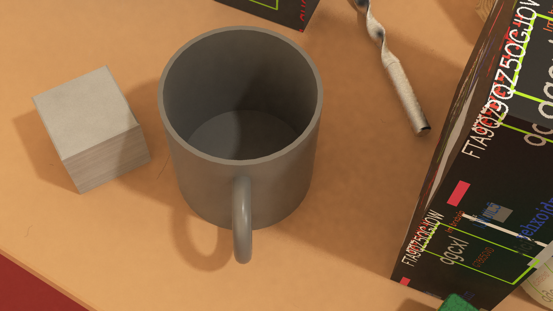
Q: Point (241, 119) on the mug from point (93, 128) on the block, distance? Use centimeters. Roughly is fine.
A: About 10 centimeters
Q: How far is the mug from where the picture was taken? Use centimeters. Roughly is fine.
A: About 47 centimeters
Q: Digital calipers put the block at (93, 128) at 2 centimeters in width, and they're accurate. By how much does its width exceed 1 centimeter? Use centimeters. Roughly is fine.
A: 1 centimeter
